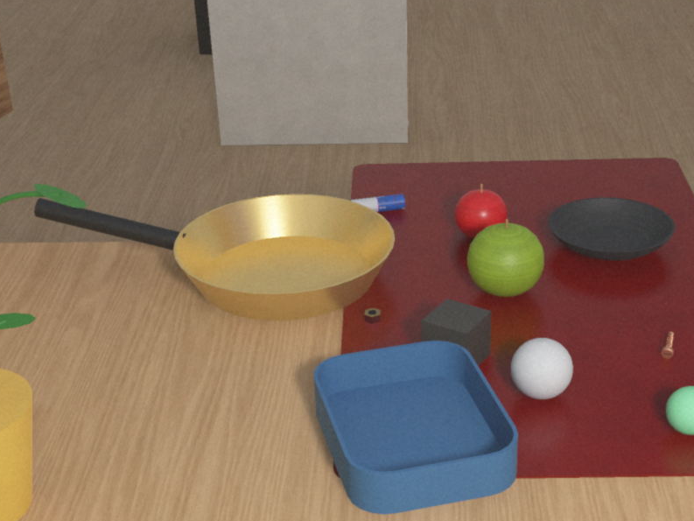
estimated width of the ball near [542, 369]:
5.5 cm.
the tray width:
15.7 cm.
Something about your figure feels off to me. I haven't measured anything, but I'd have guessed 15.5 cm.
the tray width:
15.7 cm.
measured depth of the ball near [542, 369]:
112.5 cm.
